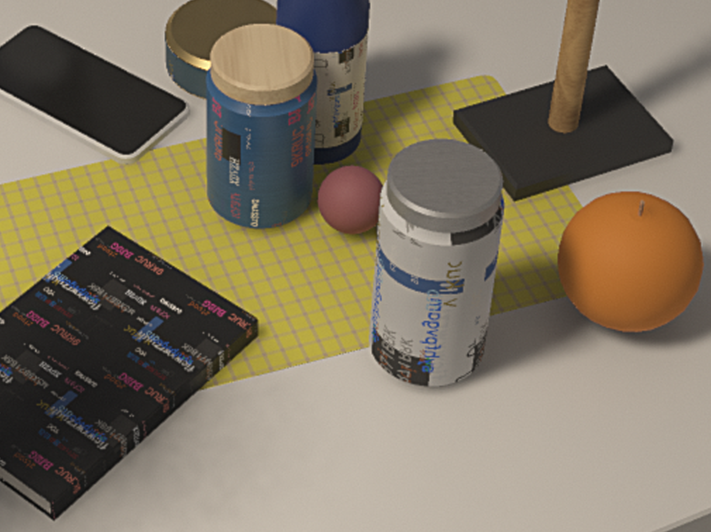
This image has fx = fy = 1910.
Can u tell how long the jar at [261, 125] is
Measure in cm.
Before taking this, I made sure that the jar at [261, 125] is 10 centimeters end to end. 10 centimeters
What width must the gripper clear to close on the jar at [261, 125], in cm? 5 centimeters
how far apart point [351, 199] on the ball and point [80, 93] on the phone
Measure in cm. 17.1 centimeters
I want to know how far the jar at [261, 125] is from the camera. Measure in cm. 88.5 centimeters
